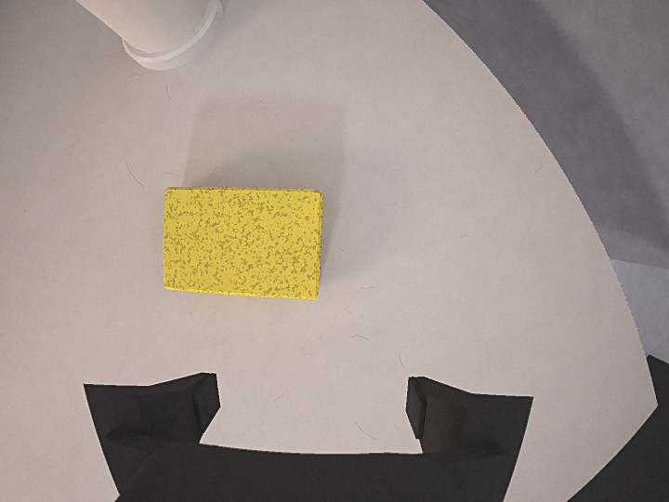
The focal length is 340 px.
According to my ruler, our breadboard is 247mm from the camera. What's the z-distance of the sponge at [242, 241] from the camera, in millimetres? 215mm.
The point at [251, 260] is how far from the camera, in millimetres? 216mm.
